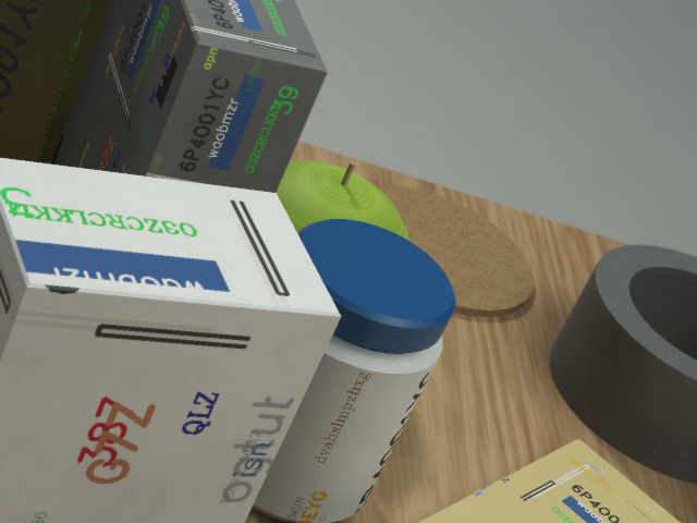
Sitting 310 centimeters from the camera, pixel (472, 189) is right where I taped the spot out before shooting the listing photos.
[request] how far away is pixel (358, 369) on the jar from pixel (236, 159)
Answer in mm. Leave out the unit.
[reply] 91
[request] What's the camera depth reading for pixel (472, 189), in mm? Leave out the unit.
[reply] 3100
